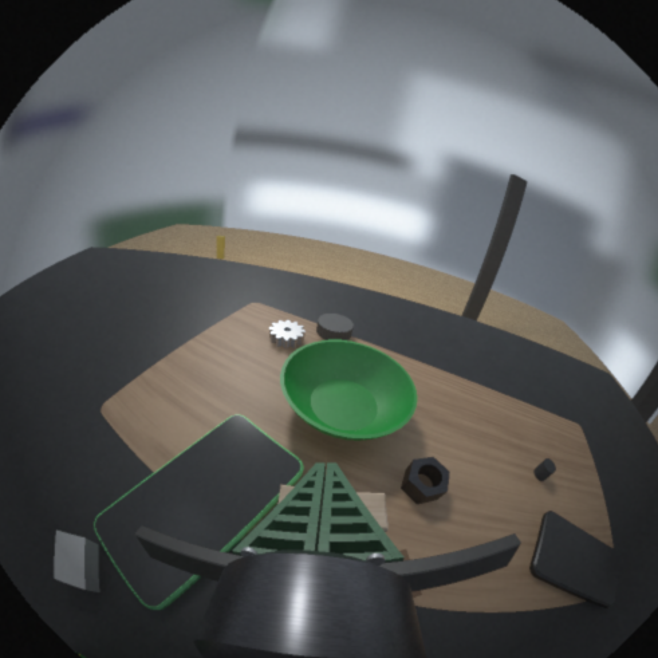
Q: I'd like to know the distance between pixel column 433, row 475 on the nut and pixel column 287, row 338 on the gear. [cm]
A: 20.3 cm
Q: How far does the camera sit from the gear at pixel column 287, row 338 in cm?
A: 28.1 cm
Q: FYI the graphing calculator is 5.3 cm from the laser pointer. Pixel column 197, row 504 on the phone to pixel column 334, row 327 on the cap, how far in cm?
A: 24.1 cm
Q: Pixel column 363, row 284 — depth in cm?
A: 276.1 cm
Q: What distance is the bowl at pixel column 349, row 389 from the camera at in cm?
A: 23.9 cm
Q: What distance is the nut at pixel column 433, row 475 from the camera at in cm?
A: 16.1 cm
